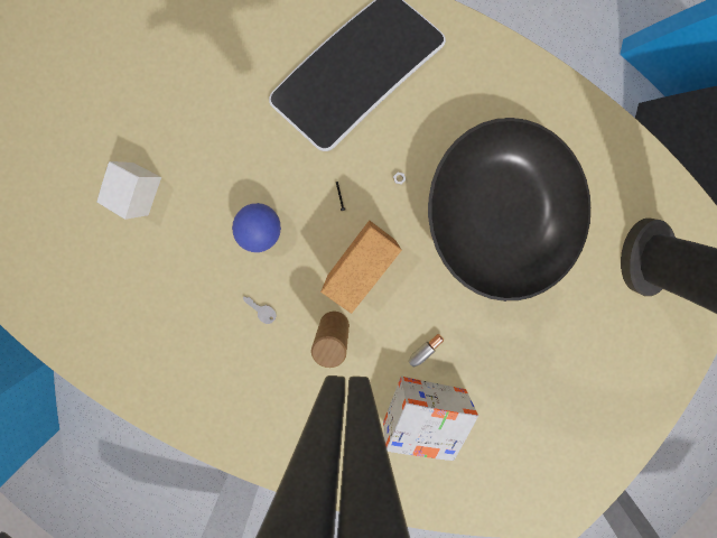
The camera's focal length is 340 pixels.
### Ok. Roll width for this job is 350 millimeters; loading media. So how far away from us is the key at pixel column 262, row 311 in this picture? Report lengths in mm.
Around 323 millimeters

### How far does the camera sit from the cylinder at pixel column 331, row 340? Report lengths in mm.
Around 266 millimeters

